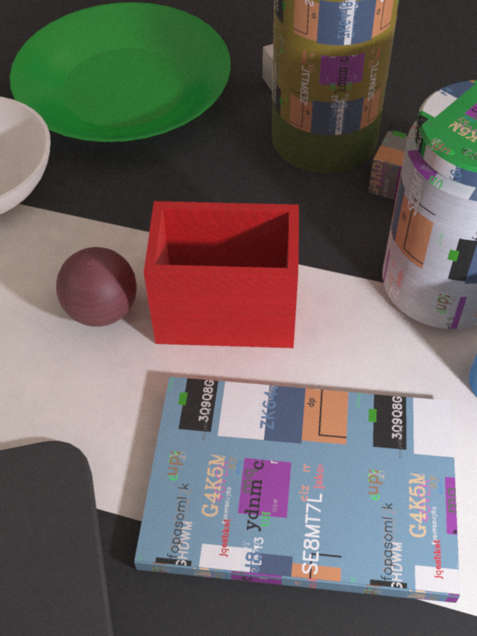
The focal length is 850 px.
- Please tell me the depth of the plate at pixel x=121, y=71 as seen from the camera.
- approx. 0.76 m
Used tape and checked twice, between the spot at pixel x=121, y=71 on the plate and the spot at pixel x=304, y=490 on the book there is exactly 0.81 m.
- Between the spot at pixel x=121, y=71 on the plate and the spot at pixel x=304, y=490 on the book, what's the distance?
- 0.81 m
